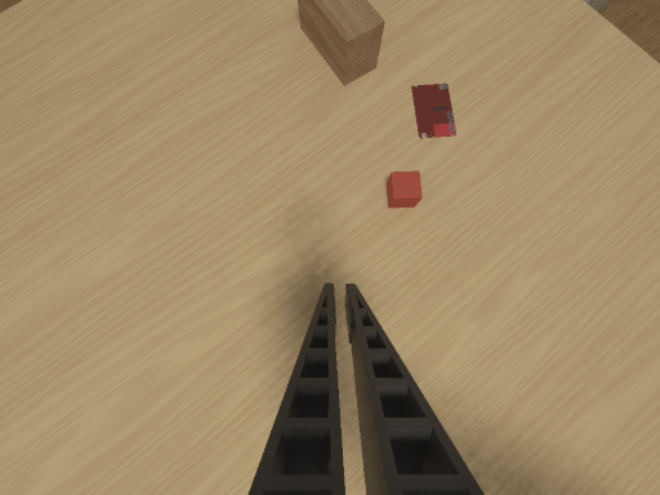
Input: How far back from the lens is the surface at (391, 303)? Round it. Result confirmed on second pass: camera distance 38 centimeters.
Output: 38 centimeters
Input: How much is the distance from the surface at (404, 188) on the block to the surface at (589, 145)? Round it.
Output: 29 centimeters
